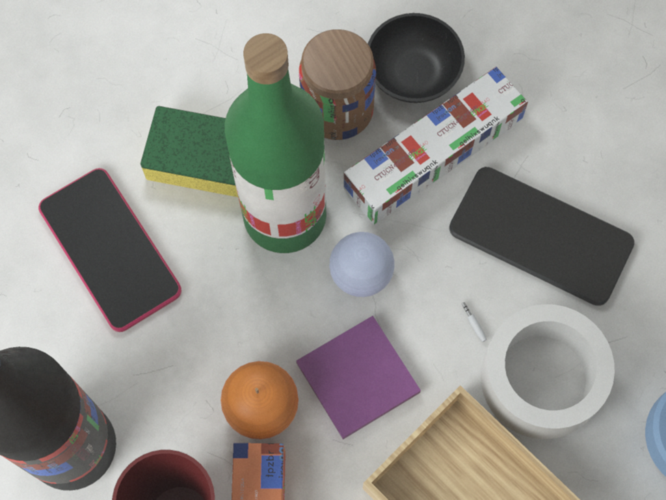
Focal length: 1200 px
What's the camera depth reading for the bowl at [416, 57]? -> 1.139 meters
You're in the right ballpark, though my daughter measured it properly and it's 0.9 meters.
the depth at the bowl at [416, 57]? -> 0.9 meters
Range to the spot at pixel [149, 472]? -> 0.749 meters
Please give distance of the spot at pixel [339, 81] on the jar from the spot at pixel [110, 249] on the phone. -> 0.201 meters
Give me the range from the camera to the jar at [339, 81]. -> 0.812 meters
